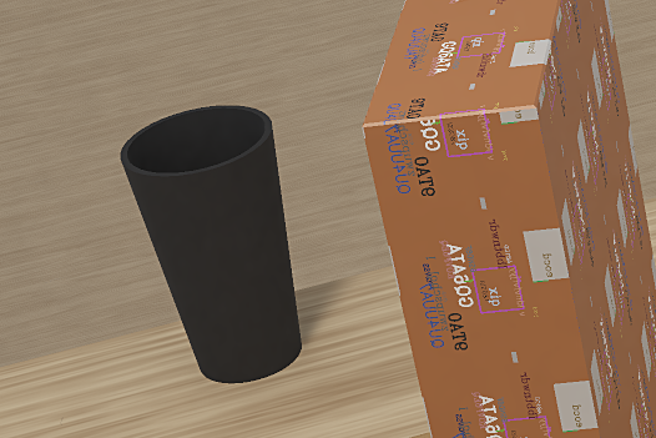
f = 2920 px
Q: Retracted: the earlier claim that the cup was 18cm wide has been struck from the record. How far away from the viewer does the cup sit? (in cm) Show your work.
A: Physical size ~ 5.8 cm
Opposite edges: (161, 267), (285, 221)
Apparent size = sqrt((285 - 161)**2 + (267 - 221)**2) = 132 px
Depth = focal length * physical size / apparent size = 2920 * 5.8 / 132 = 128.3 cm
